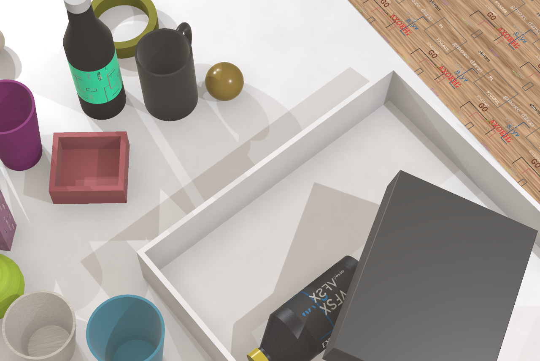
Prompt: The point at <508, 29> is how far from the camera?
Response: 2.65 m.

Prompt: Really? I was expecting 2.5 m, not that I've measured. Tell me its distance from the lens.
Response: 2.65 m.

